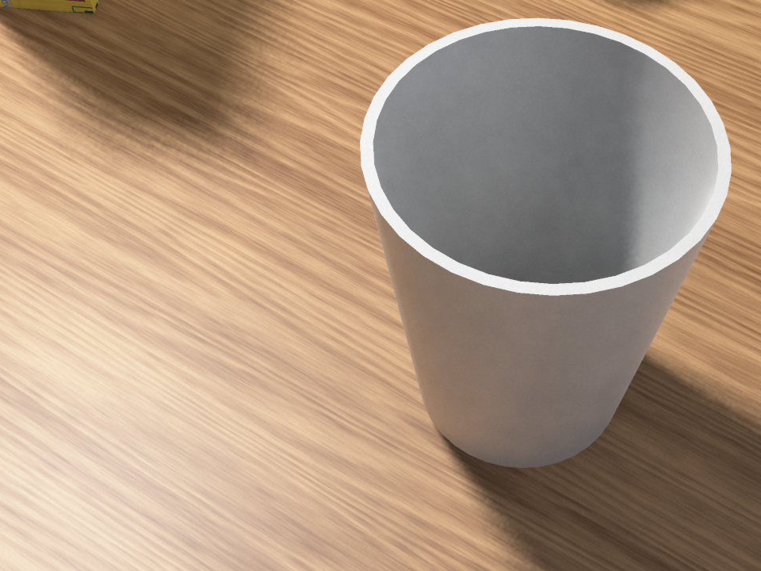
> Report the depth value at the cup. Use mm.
Approx. 350 millimetres
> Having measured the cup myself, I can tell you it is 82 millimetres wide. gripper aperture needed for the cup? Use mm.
82 millimetres
